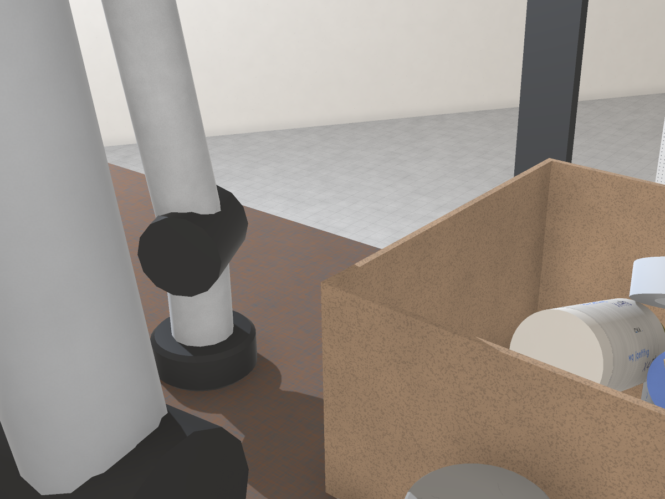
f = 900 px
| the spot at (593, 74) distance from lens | 148.8 inches. |
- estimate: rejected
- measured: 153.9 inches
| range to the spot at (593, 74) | 153.9 inches. |
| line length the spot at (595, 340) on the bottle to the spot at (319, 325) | 14.9 inches. |
